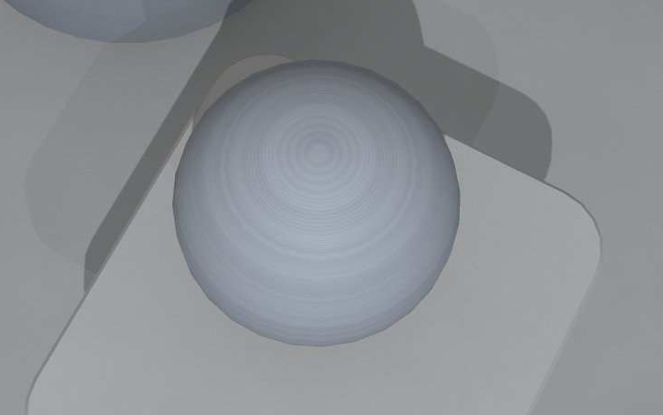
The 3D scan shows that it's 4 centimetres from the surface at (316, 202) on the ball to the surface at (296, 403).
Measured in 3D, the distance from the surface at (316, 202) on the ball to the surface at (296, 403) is 4 centimetres.
